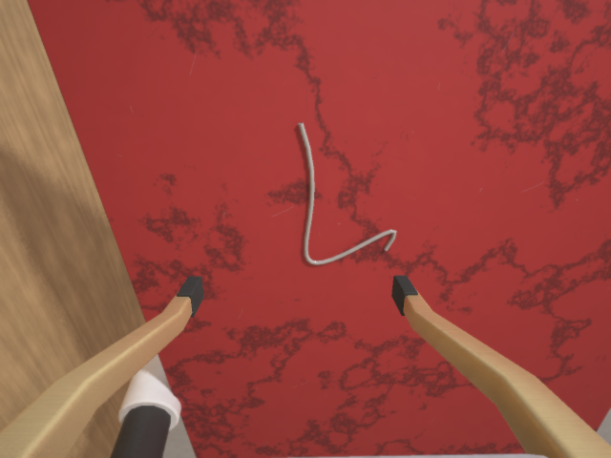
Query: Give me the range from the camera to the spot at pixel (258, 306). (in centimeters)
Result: about 48.2 centimeters
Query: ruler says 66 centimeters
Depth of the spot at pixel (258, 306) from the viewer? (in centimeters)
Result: 66 centimeters
